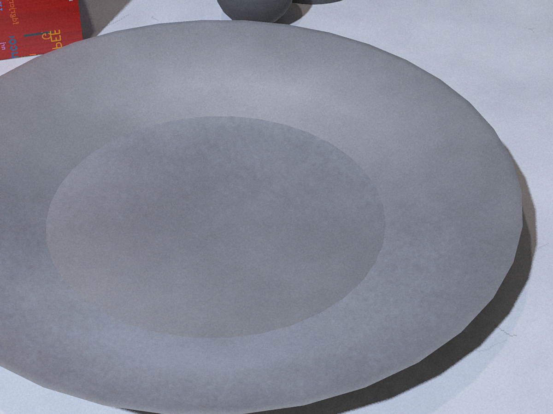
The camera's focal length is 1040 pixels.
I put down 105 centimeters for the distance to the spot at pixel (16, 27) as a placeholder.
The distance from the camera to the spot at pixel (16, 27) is 48 centimeters.
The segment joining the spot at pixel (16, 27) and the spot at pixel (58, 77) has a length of 5 centimeters.
